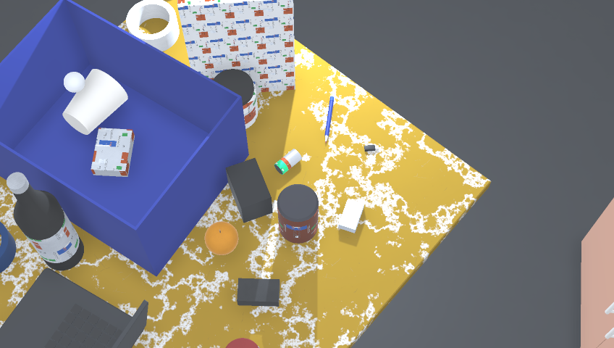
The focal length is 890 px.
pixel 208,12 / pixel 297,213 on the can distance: 0.4 m
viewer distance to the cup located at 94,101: 1.7 m
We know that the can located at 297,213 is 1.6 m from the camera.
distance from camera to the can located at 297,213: 1.6 m
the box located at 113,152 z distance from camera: 1.7 m
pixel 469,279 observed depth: 2.6 m
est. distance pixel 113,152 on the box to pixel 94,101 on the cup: 0.1 m
